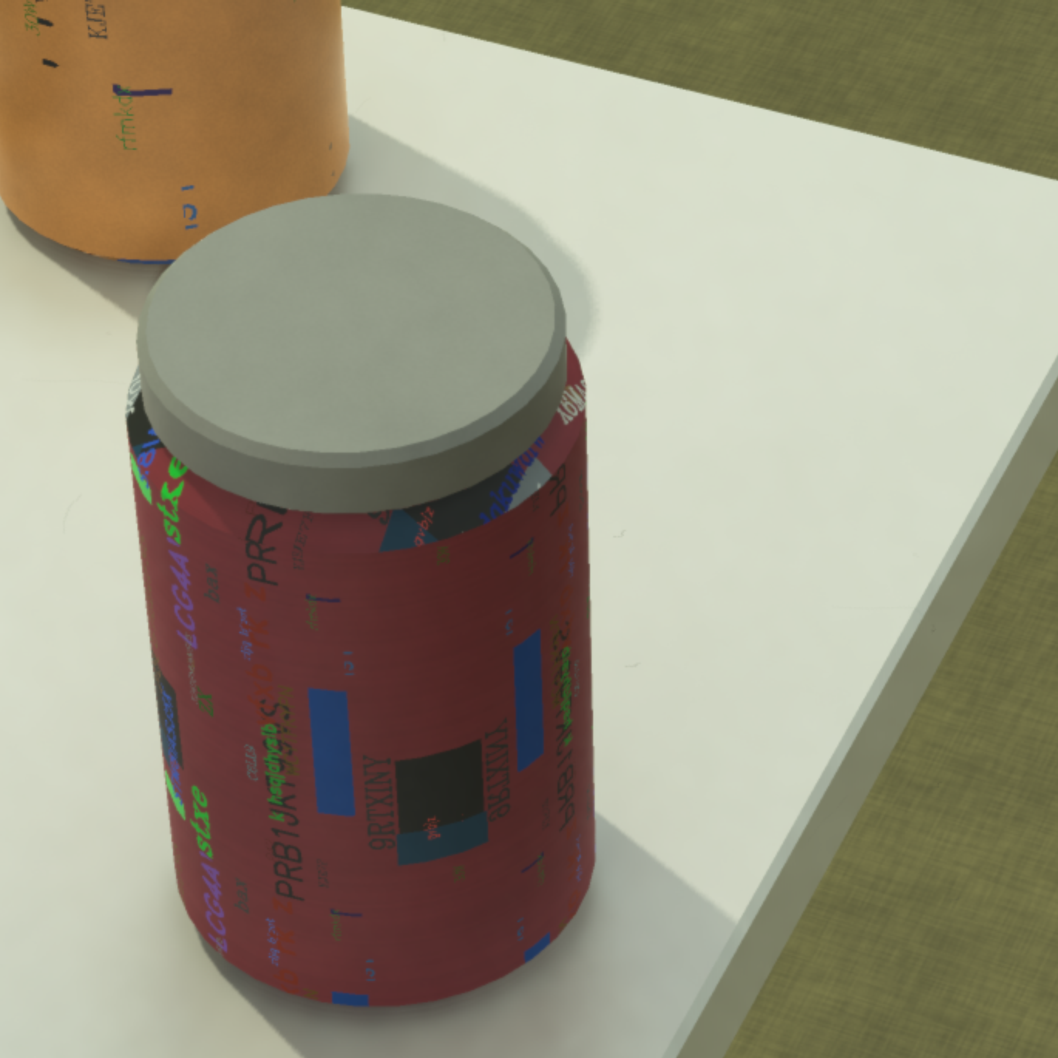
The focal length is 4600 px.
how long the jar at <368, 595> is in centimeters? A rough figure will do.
16
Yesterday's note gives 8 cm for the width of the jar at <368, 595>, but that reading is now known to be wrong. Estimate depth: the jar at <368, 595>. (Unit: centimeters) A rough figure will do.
86
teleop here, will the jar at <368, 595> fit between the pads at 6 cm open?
no
